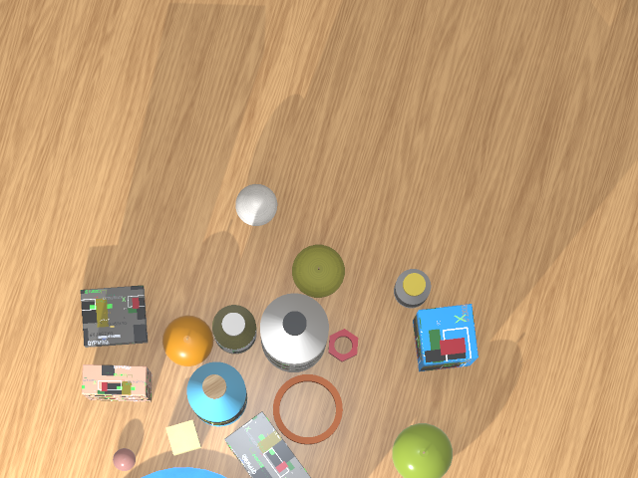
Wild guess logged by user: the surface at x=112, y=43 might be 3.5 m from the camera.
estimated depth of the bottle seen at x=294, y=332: 3.78 m
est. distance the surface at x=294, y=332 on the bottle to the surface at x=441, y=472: 0.36 m
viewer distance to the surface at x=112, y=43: 4.13 m
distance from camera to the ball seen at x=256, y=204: 4.05 m
